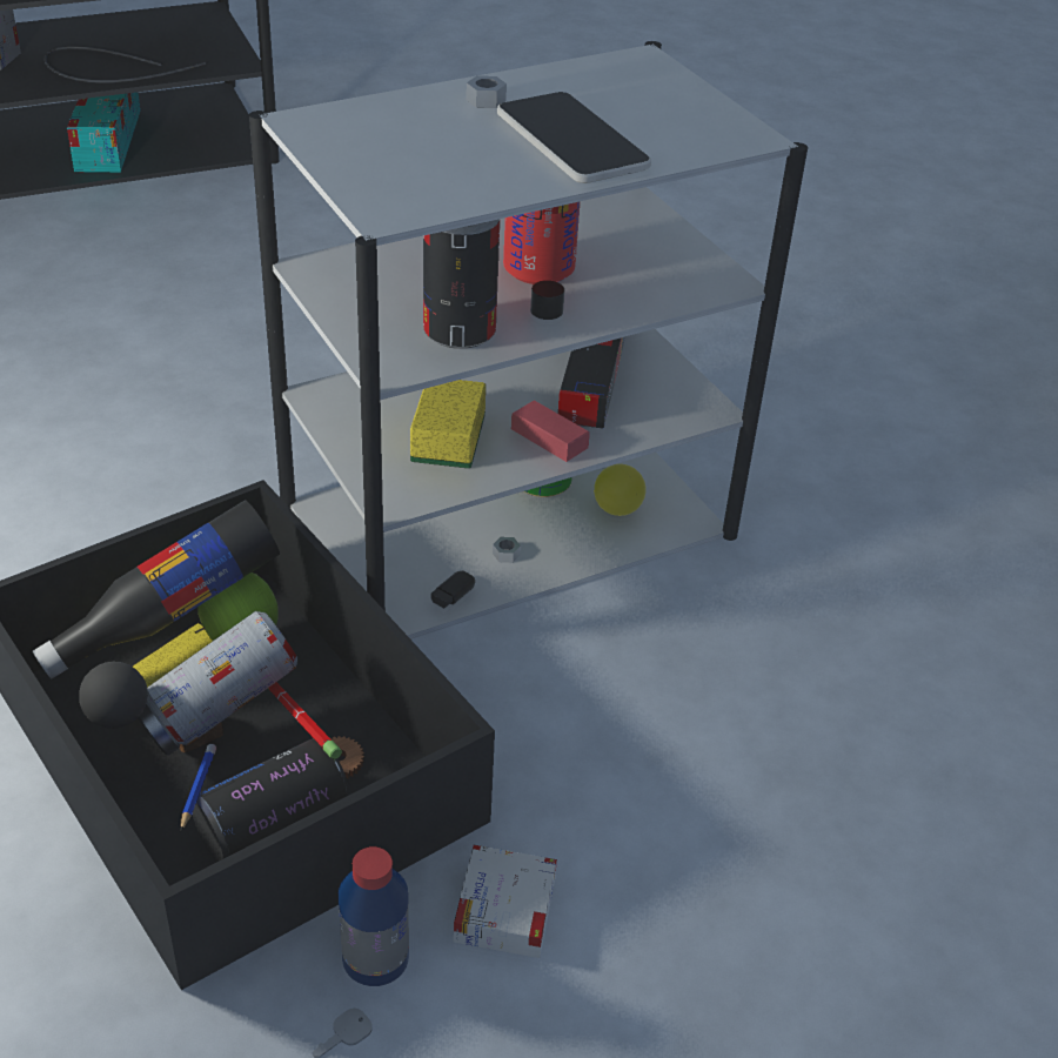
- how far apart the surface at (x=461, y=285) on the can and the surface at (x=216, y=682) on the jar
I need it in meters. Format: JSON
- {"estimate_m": 0.4}
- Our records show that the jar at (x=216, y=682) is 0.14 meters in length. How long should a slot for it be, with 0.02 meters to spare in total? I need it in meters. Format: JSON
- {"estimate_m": 0.16}
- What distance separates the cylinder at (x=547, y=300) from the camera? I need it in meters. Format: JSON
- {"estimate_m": 1.35}
